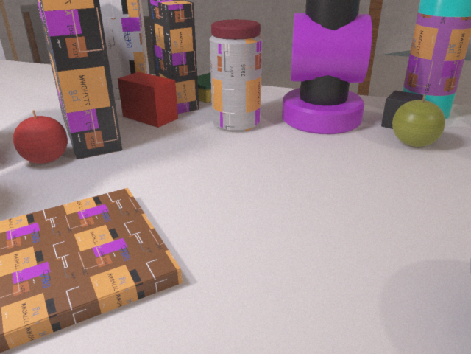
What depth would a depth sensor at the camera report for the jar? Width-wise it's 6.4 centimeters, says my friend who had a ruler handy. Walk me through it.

Physical span = 6.4 cm (from the question)
Edges: (210, 75), (260, 75)
Apparent span = 260 - 210 = 50 px
Focal length ~ 420 px
Depth = focal length * physical span / apparent span = 420 * 6.4 / 50 = 53.8 cm
